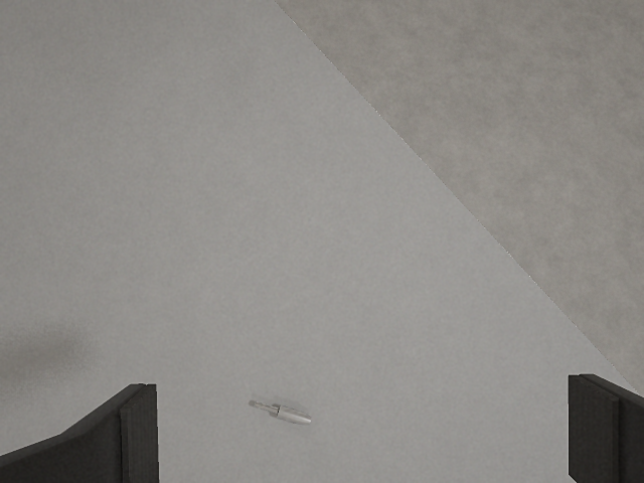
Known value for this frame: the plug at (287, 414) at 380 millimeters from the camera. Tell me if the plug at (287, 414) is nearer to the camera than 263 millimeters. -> No.
